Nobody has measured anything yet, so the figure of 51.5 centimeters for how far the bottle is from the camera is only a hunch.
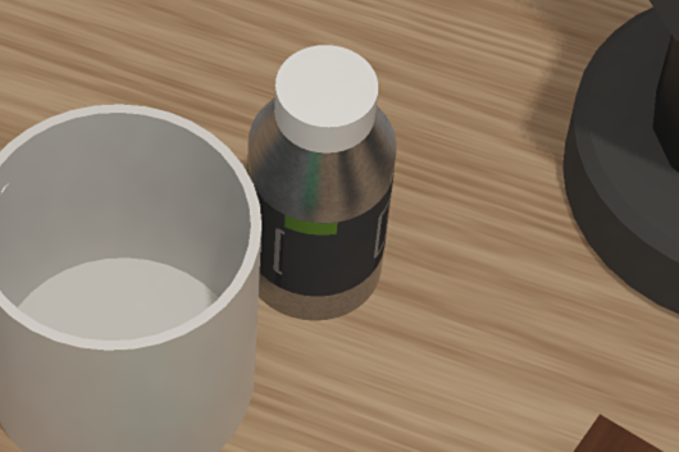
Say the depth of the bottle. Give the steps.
Real size ≈ 4.3 cm
Opposite edges: (248, 175), (391, 190)
Apparent size = √((391 − 248)² + (190 − 175)²) = 144 px
Focal length ≈ 2300 px
Distance = focal length × real size ÷ apparent size = 2300 × 4.3 ÷ 144 = 68.7 cm
